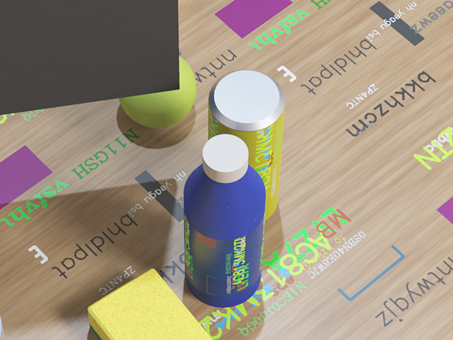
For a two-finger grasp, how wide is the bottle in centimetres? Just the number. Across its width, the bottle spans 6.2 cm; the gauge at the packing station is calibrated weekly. 6.2
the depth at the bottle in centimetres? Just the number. 125.3
